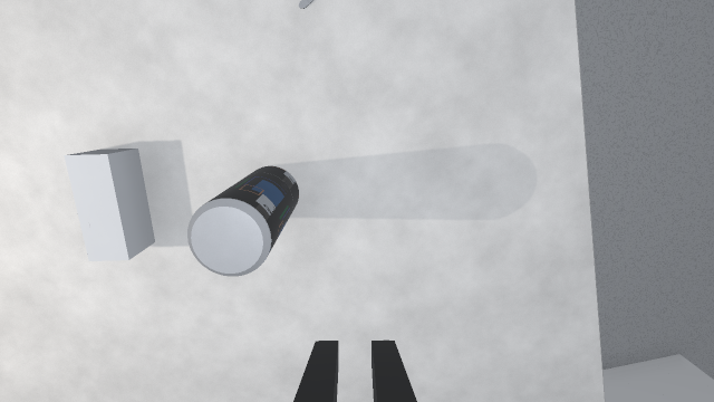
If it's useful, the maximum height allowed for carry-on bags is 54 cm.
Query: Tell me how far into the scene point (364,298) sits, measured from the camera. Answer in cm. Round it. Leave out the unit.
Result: 39
